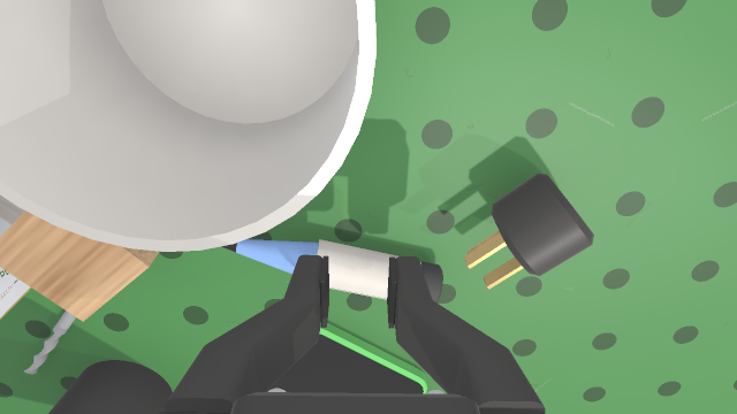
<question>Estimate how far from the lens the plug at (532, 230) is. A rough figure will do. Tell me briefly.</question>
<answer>The plug at (532, 230) is at a depth of 16 cm.</answer>
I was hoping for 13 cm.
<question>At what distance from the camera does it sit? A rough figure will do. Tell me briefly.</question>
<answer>The camera is separated from the plug at (532, 230) by 16 cm.</answer>
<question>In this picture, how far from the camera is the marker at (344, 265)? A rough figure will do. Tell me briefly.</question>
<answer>The marker at (344, 265) has a depth from the camera of 18 cm.</answer>
